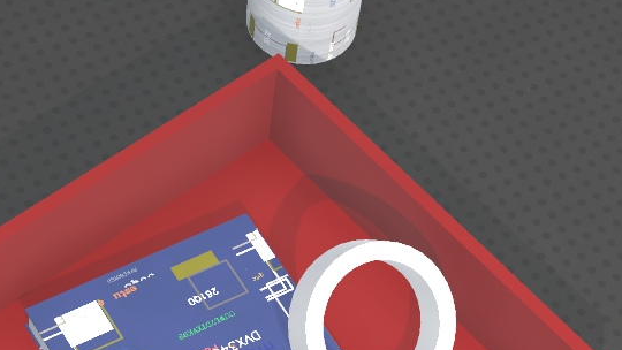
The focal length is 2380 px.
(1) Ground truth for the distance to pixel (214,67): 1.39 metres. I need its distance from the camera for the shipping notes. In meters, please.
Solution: 1.39 metres
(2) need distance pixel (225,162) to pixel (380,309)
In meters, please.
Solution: 0.13 metres
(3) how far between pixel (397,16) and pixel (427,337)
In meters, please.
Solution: 0.25 metres
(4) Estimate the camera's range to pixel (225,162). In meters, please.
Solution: 1.34 metres
